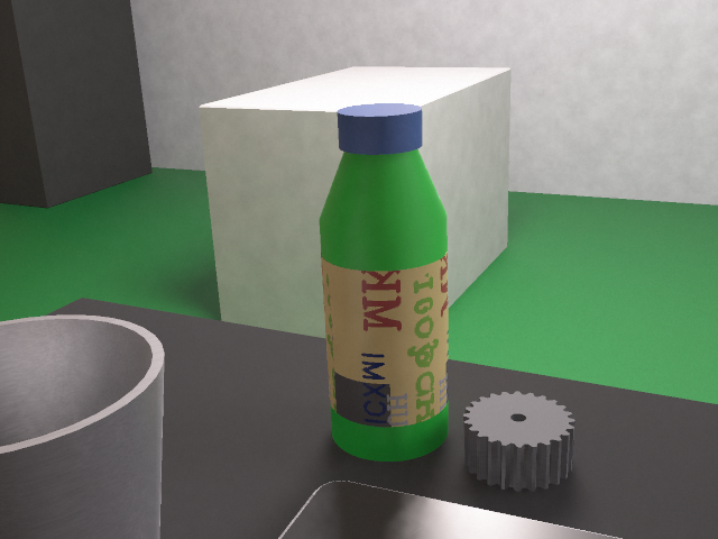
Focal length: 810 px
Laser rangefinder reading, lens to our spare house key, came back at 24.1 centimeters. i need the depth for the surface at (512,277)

roughly 224 centimeters

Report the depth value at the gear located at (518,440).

roughly 28.5 centimeters

